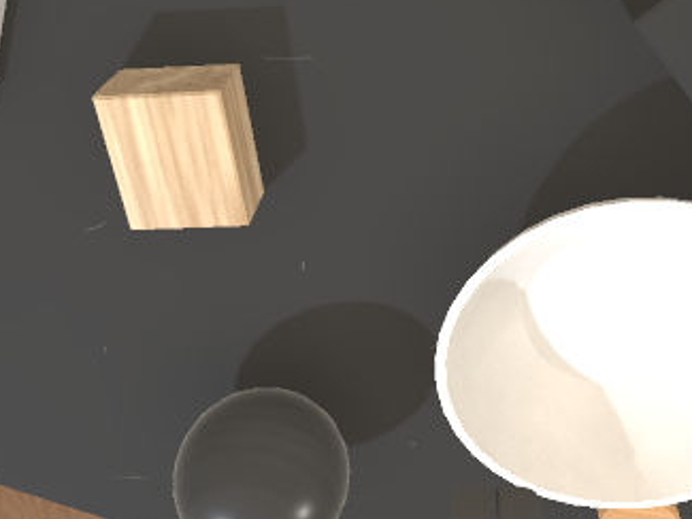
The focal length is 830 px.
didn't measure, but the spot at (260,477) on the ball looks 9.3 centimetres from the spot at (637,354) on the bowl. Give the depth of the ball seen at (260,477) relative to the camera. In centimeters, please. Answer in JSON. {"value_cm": 25.5}
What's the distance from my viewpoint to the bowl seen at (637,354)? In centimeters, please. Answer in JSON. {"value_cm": 26.6}
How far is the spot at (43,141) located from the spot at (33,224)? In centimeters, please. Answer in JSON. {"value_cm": 3.1}
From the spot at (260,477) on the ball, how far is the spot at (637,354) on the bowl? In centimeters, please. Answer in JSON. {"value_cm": 12.5}
